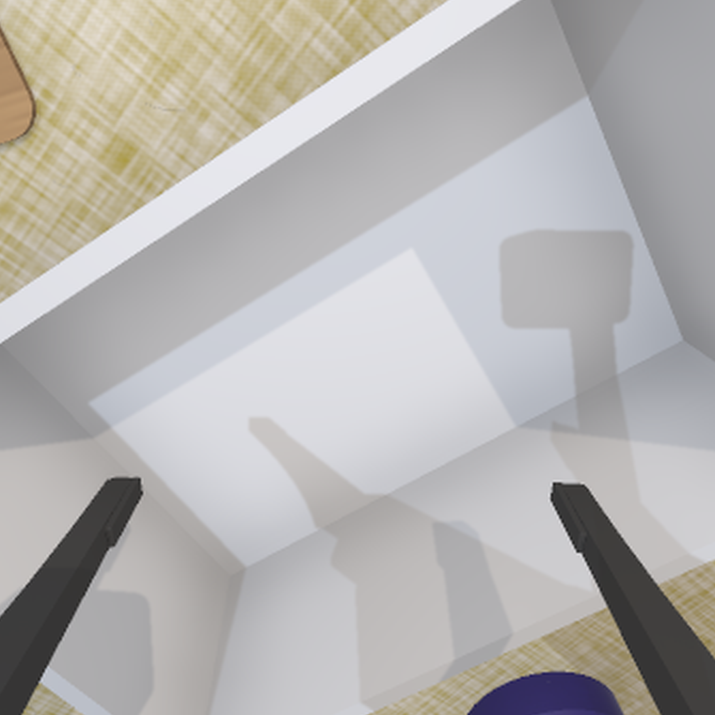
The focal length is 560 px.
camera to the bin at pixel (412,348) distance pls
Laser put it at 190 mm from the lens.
190 mm.
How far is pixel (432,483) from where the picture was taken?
208 mm.
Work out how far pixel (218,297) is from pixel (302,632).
112 mm.
